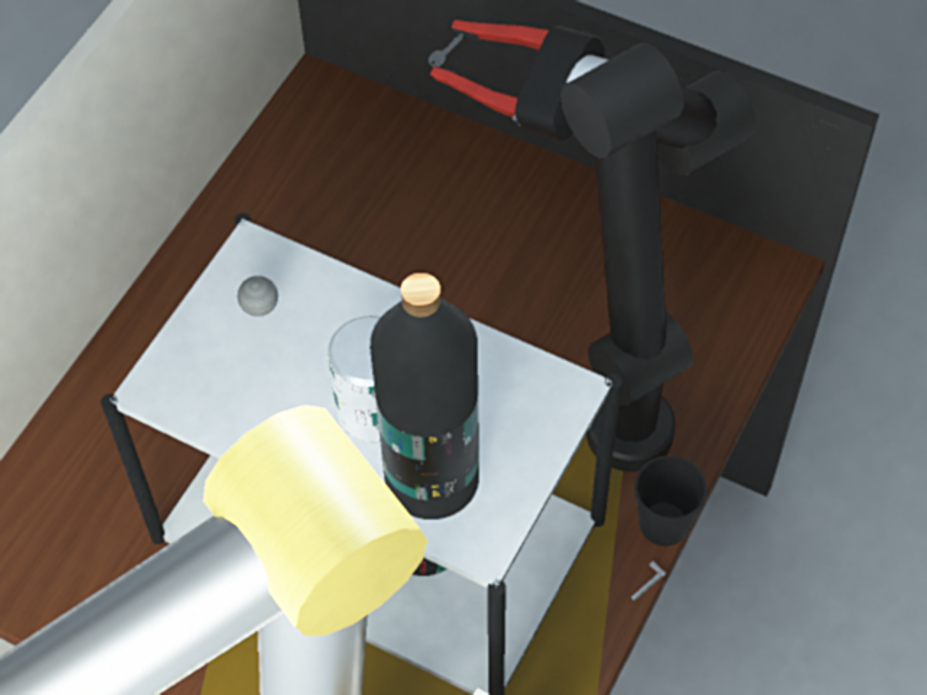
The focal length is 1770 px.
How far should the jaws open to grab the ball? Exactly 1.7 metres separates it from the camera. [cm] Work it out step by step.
Depth = 170.0 cm, as given
Edges: (238, 296), (277, 296)
Size in the image = 277 - 238 = 39 px
Physical size = depth · size in the image / focal length = 170.0 · 39 / 1770 = 3.7 cm
